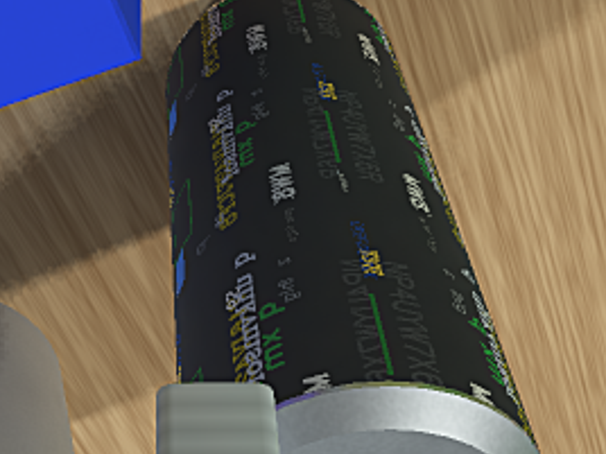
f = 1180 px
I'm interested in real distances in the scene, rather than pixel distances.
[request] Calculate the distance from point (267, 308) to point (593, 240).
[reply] roughly 16.3 cm
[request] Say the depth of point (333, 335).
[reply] Close to 16.5 cm.
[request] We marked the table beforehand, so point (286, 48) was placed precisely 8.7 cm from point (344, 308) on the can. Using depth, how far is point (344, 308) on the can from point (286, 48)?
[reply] From what you told me, 8.7 cm.
